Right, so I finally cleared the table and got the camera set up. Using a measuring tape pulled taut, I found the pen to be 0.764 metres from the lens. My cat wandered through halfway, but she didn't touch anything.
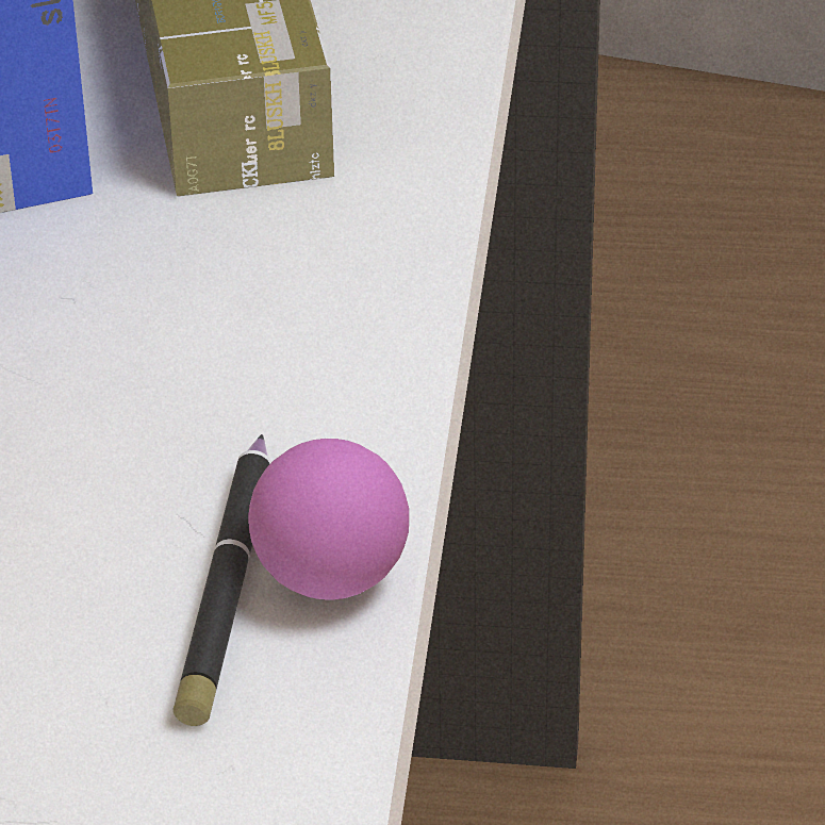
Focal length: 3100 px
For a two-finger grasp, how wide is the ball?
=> Around 0.039 metres.
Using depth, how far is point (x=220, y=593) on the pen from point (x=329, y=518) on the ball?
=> Around 0.037 metres.
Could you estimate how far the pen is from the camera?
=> 0.764 metres.
